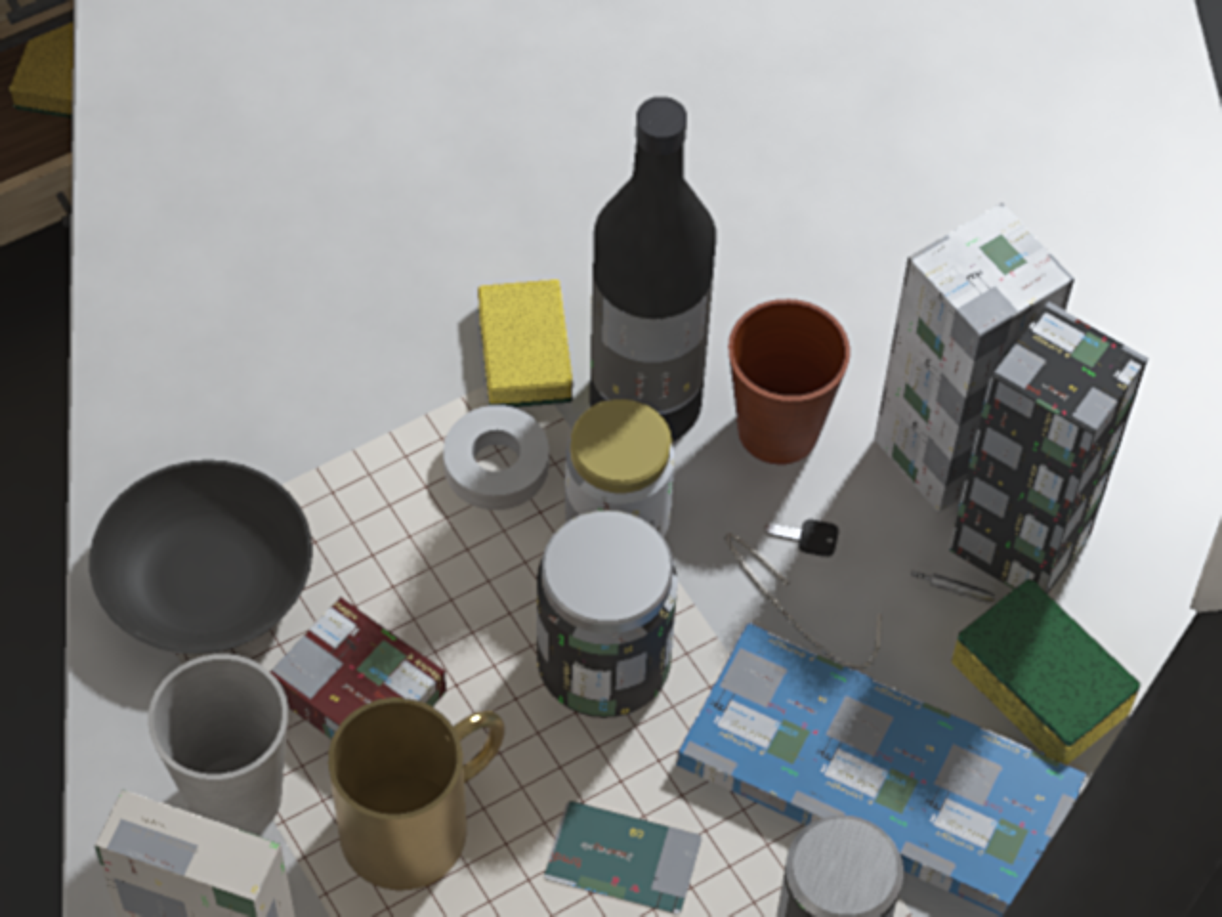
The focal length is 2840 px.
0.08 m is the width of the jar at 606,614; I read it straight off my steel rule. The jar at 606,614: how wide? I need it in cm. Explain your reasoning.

Physical size = 8.0 cm (given)
No estimate is needed, so the answer is 8.0 cm.
